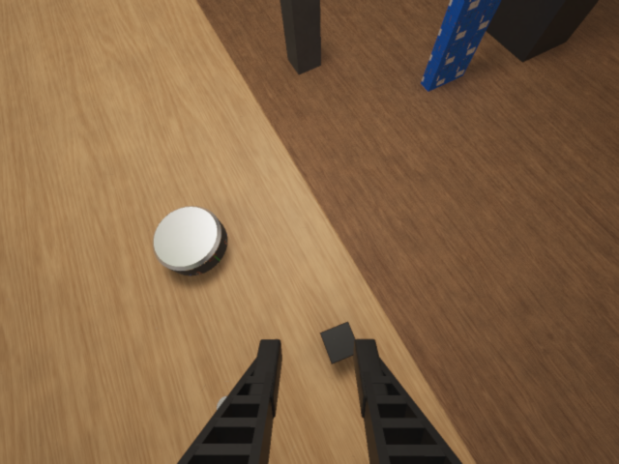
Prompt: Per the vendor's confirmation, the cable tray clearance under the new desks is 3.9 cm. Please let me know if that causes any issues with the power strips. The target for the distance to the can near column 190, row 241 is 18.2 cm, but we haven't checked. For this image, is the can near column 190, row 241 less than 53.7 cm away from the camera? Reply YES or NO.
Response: YES

